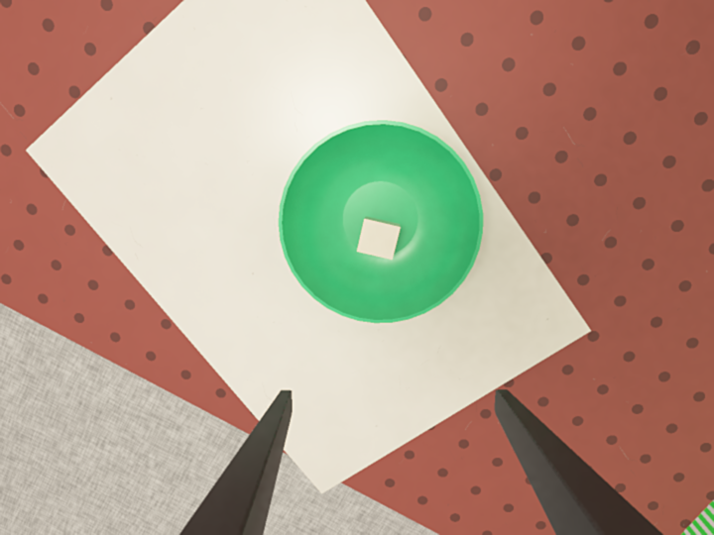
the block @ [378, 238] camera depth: 39.1 cm
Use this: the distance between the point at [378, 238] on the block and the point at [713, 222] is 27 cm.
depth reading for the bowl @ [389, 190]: 37.5 cm
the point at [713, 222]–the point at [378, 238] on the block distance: 27 cm
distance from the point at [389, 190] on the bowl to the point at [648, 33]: 22.2 cm
